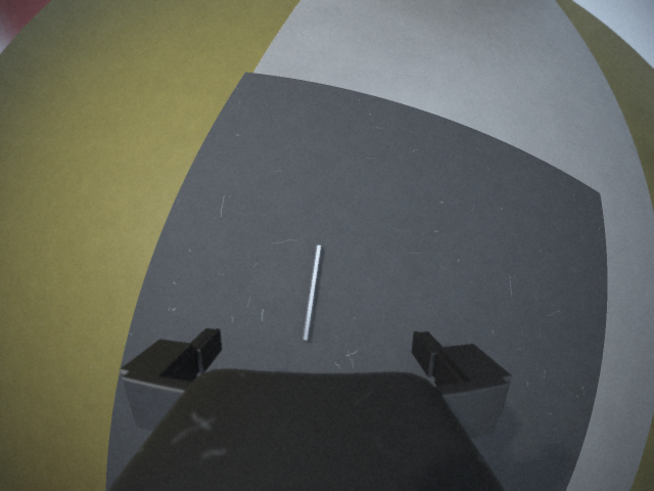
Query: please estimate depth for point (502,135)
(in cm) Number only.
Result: 21.8
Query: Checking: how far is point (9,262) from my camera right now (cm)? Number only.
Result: 72.7
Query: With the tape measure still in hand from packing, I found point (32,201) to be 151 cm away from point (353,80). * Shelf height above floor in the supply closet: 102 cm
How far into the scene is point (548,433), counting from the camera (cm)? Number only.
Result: 15.4
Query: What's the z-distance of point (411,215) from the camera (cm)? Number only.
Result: 19.8
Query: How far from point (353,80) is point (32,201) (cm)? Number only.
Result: 151
